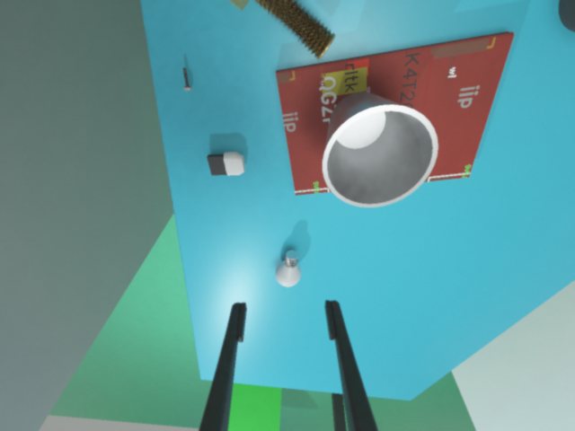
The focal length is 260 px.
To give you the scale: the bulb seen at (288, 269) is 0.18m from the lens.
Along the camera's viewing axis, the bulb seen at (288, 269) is 0.18m out.
